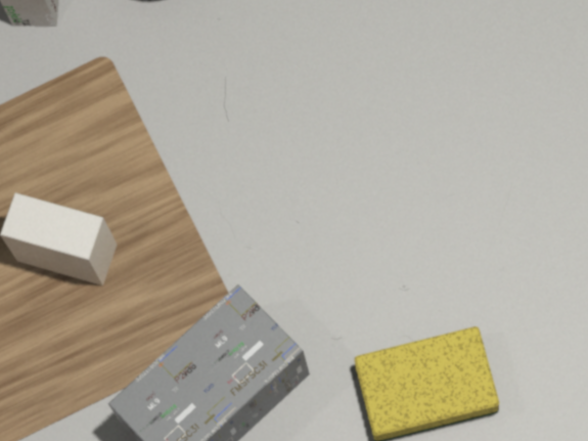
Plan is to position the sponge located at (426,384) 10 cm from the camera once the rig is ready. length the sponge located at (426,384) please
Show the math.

Distance ~ 173.9 cm
Edges: (364, 399), (489, 368)
Size in pixels = sqrt((489 - 364)**2 + (399 - 368)**2) = 129 px
Focal length ~ 2330 px
Actual size = distance * size in pixels / focal length = 173.9 * 129 / 2330 = 9.6 cm
